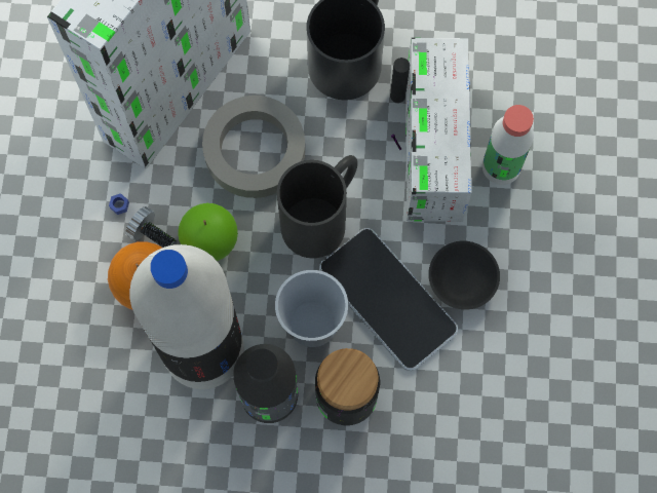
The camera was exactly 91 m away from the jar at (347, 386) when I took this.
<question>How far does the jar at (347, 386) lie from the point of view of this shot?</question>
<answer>It looks closer to 1.24 m, so I'd double-check that 91 m.</answer>
